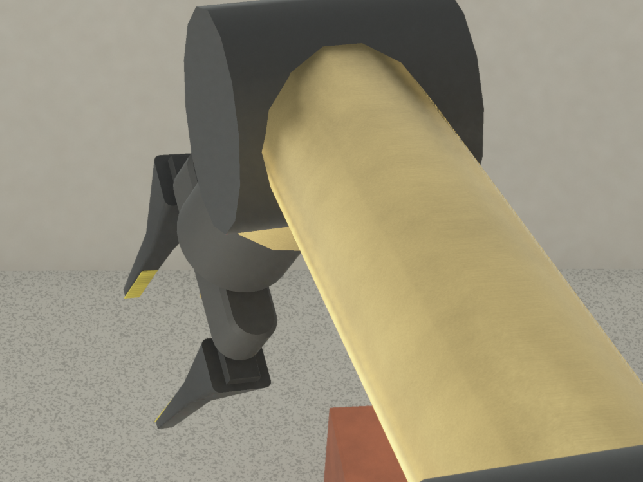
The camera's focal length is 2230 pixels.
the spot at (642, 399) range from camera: 0.667 m
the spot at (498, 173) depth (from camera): 3.357 m
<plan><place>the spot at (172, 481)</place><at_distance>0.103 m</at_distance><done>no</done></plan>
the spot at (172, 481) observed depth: 3.032 m
